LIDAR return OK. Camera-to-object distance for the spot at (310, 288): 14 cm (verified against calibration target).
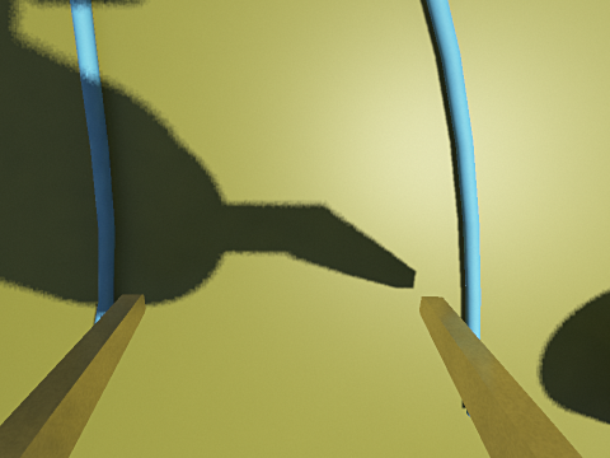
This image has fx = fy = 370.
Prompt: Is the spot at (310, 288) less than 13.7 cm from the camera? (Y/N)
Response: N

